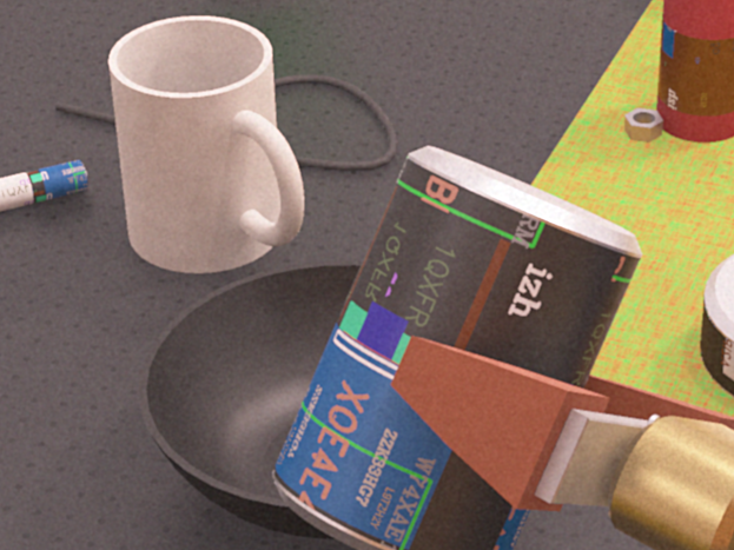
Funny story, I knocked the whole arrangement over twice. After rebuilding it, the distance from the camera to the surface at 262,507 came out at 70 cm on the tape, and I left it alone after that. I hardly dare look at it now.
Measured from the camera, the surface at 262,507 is 70 cm away.
